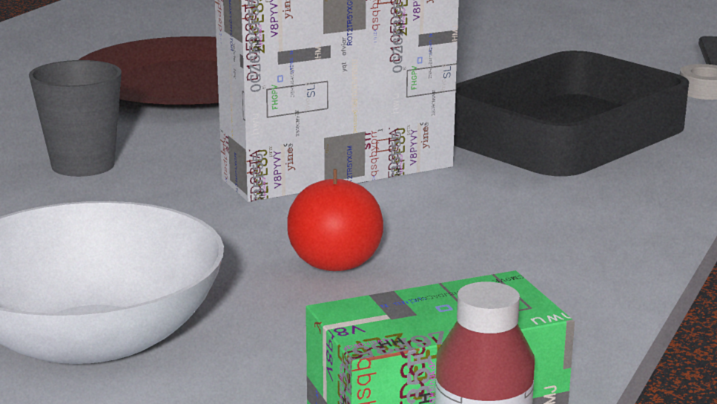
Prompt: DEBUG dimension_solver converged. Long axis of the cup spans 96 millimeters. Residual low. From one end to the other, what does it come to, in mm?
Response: 96 millimeters

